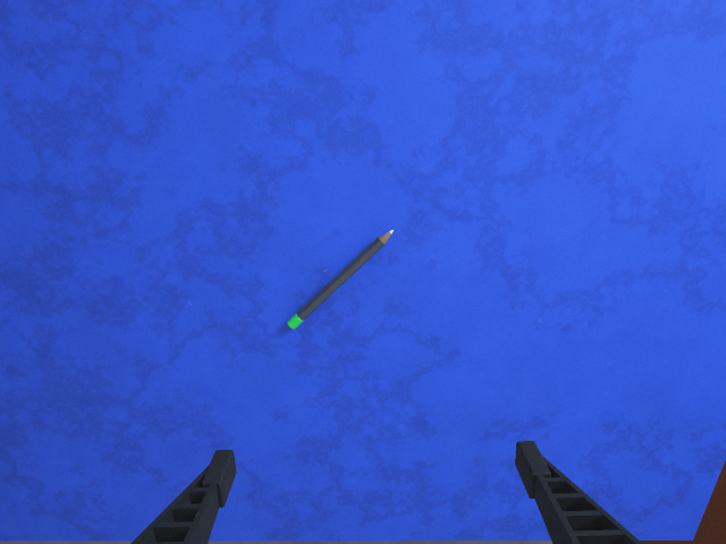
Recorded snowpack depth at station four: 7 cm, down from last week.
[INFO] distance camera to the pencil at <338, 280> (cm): 45
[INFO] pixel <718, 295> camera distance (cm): 50
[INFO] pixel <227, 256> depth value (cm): 45
